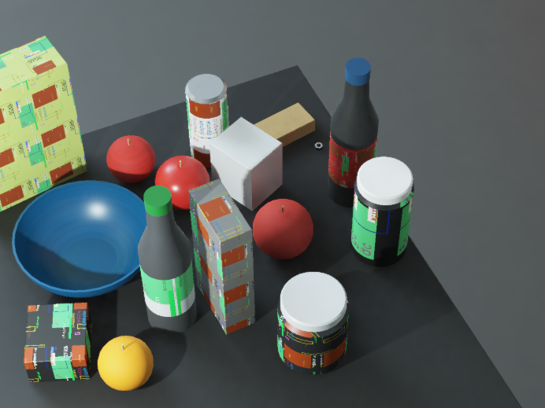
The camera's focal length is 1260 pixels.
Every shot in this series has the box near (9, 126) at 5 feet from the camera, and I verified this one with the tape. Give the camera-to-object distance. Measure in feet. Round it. 5 feet
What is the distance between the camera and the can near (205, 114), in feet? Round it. 5 feet
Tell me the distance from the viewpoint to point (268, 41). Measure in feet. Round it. 10 feet
